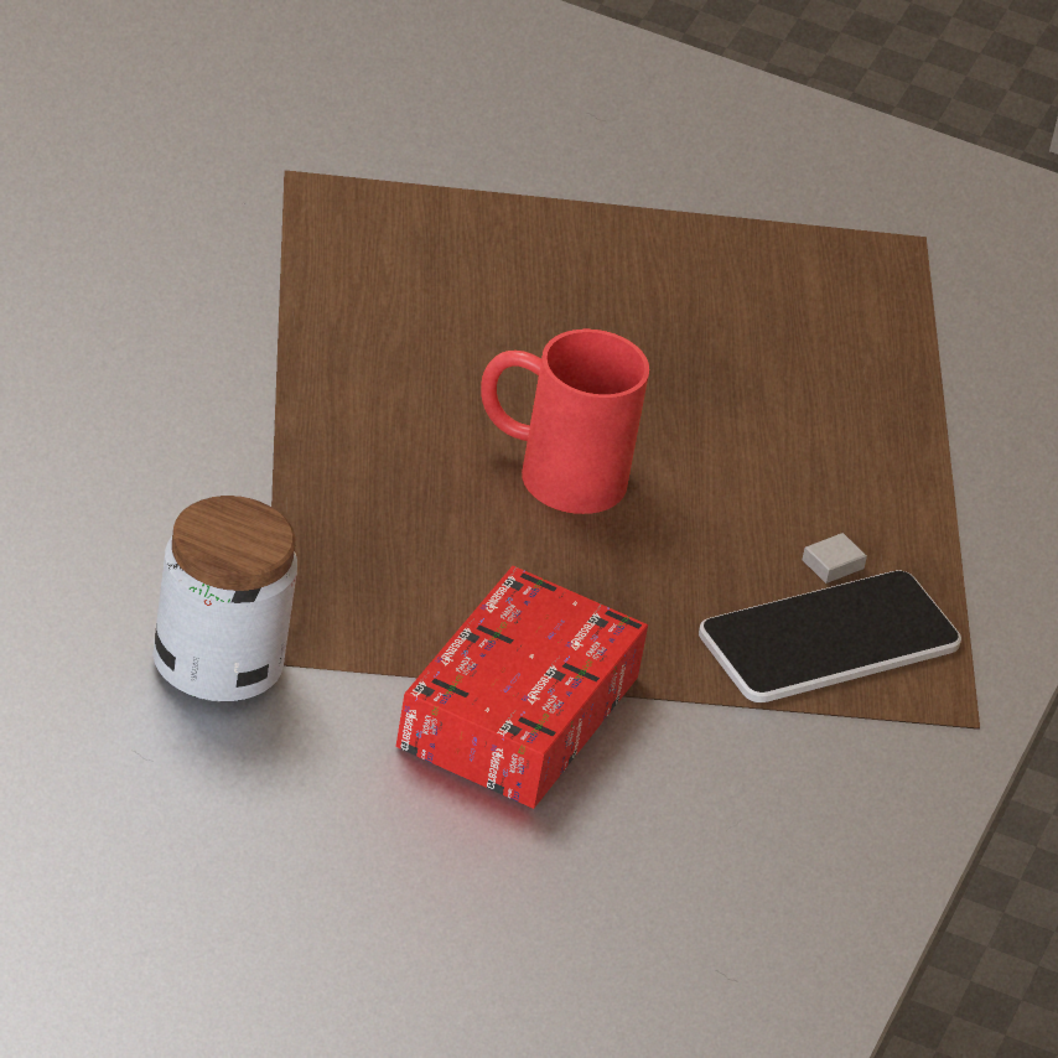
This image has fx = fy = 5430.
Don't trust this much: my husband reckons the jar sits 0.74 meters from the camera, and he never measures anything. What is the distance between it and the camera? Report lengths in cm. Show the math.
Actual span ≈ 7.7 cm
Edge pixels: (160, 590), (291, 606)
Span in pixels = √((291 - 160)² + (606 - 590)²) = 132 px
Distance = focal length · actual span / span in pixels = 5430 · 7.7 / 132 = 316.8 cm
